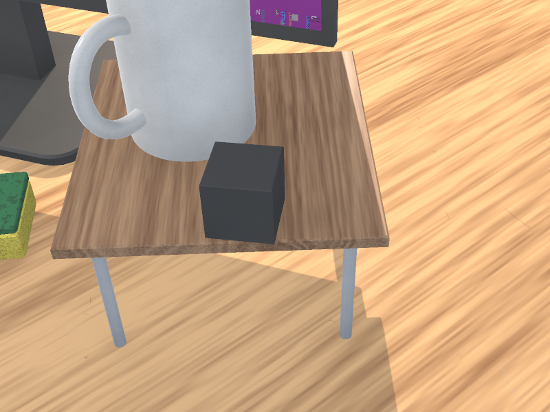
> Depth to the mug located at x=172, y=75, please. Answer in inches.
Somewhere near 14.9 inches.
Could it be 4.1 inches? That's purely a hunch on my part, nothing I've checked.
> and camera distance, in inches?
14.9 inches.
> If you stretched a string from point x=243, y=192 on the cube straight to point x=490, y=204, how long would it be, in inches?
Just about 9.5 inches.
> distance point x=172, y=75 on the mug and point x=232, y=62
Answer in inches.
Just about 1.2 inches.
